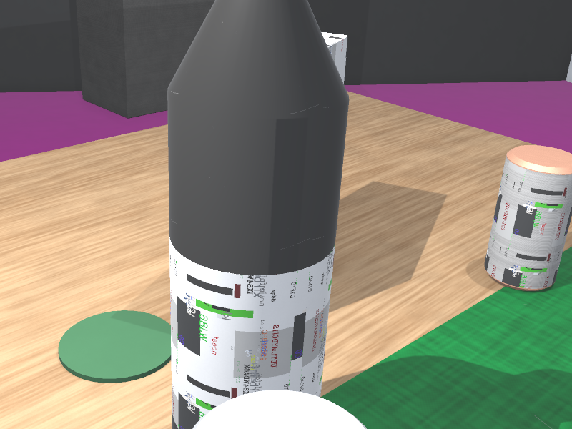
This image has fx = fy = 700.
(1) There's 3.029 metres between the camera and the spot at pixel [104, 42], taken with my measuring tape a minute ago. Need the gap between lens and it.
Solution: That's given as 3.029 metres.
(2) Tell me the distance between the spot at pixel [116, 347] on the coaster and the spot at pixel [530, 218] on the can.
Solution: I get 0.366 metres.
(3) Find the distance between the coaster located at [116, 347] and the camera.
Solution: Depth: 0.525 metres.
